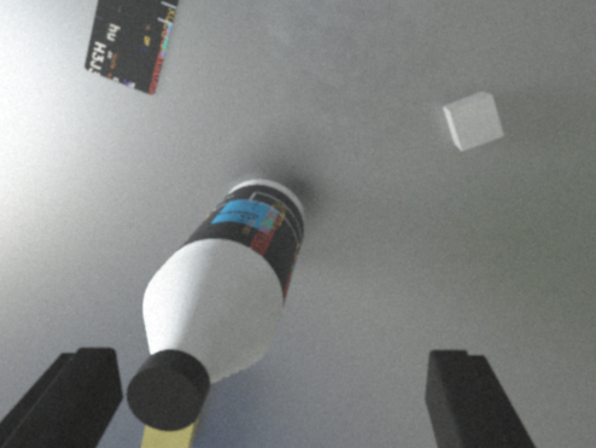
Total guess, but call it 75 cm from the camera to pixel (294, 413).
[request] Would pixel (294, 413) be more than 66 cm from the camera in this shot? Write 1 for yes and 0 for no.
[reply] 0
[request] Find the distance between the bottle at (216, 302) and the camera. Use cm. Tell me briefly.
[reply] It's about 24 cm away.
